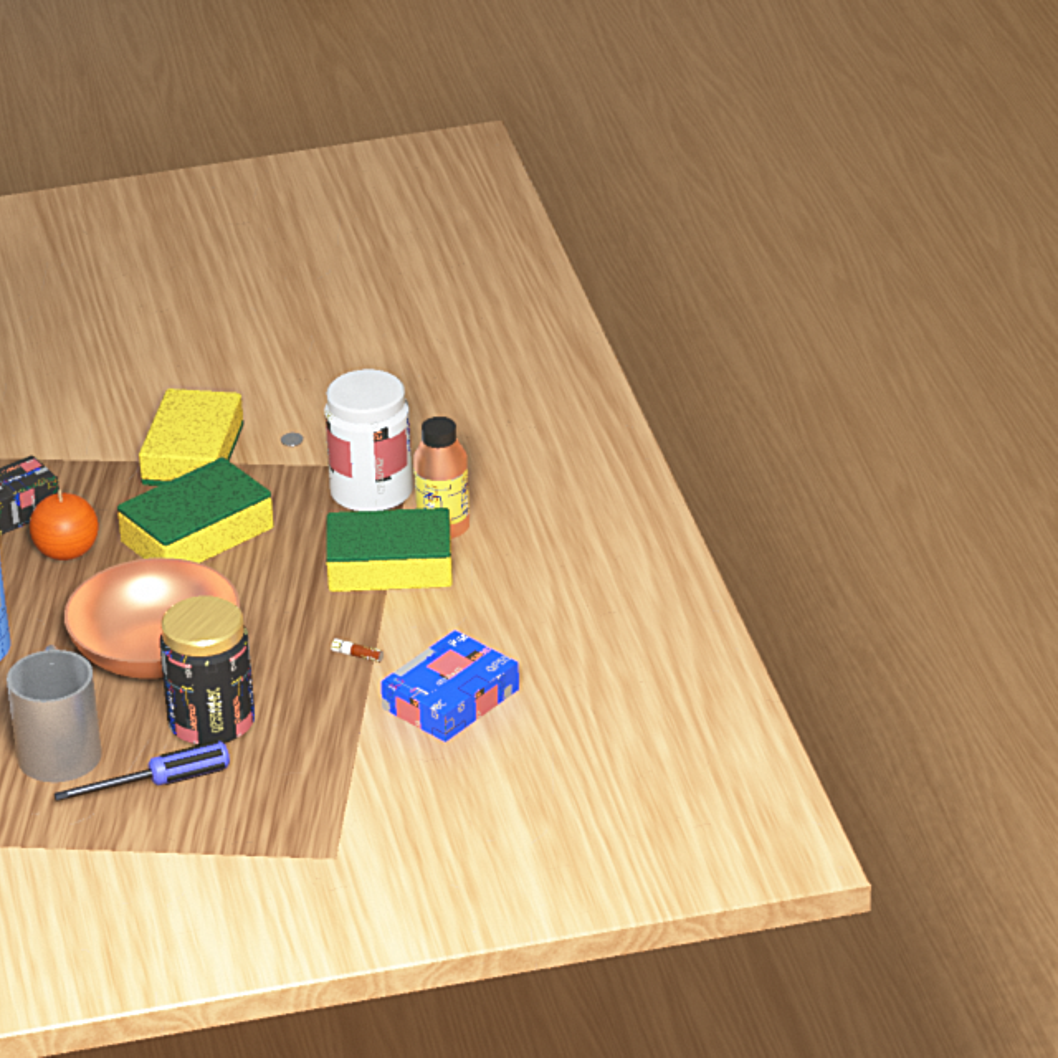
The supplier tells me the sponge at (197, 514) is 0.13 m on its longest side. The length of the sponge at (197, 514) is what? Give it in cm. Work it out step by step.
Physical size = 13.0 cm (given)
There's nothing to calculate: the length is 13.0 cm.
